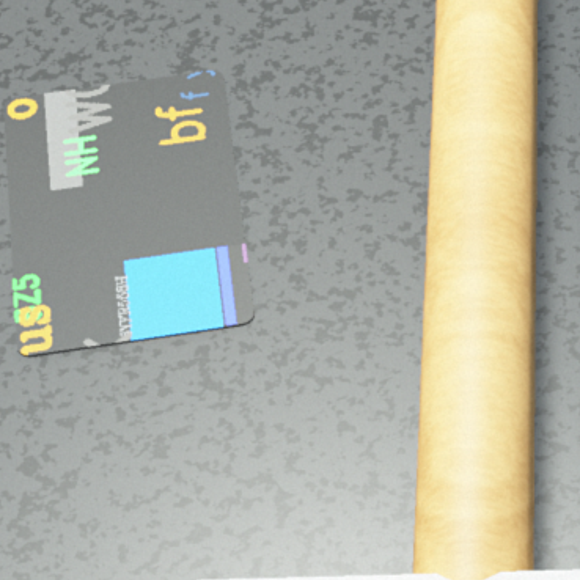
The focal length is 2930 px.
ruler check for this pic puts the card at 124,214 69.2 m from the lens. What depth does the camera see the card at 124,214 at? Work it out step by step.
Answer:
69.2 m can't be right, so I'll go by the picture.
True span ~ 5.4 cm
Endpoints: (11, 228), (239, 198)
Apparent span = sqrt((239 - 11)**2 + (228 - 198)**2) = 230 px
Distance from the camera = focal length * true span / apparent span = 2930 * 5.4 / 230 = 68.8 cm
